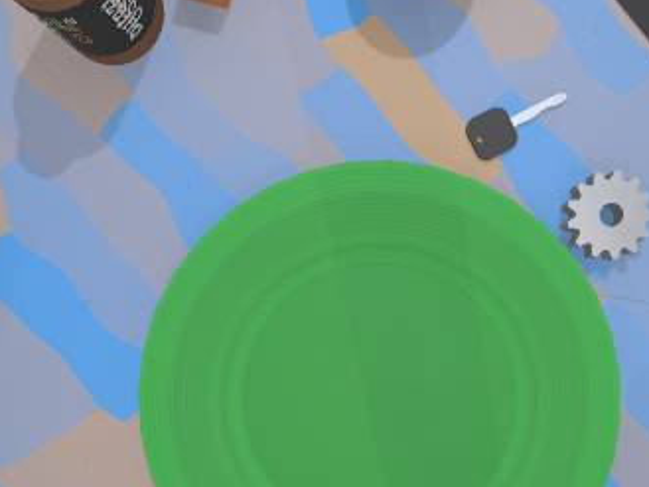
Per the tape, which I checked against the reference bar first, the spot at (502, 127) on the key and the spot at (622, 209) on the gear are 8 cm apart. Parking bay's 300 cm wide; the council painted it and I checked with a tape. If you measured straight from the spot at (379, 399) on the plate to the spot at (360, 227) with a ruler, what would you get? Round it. 10 cm.
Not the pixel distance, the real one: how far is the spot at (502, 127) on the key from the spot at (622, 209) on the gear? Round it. 8 cm.
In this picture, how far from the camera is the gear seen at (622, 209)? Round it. 36 cm.
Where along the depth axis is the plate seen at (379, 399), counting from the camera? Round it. 38 cm.
